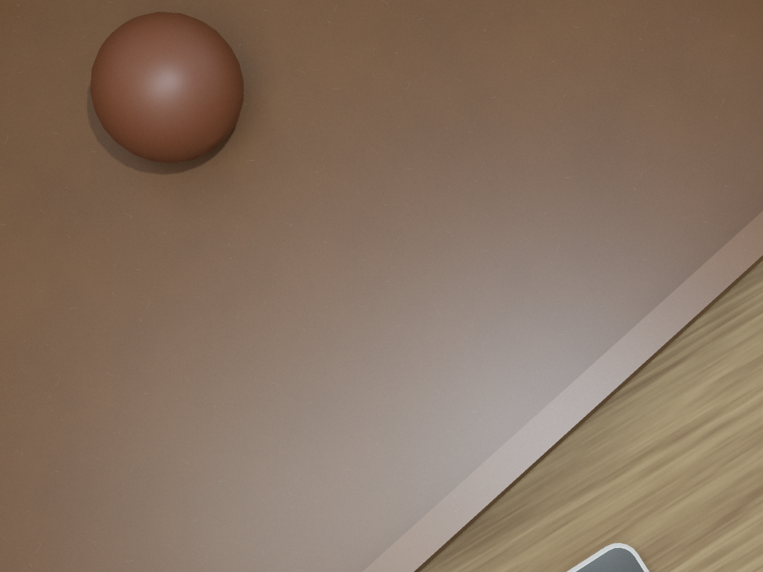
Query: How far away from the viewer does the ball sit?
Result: 57.6 cm.
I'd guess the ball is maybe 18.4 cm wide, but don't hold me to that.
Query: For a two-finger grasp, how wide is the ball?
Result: 6.5 cm.
